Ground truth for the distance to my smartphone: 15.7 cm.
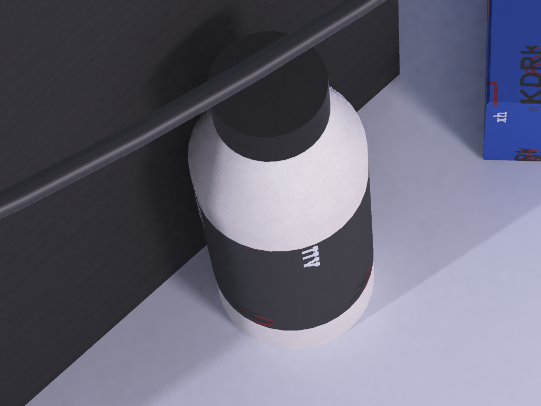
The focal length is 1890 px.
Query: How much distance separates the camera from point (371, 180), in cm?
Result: 58.2 cm
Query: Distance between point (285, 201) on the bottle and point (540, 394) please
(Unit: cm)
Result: 11.5 cm
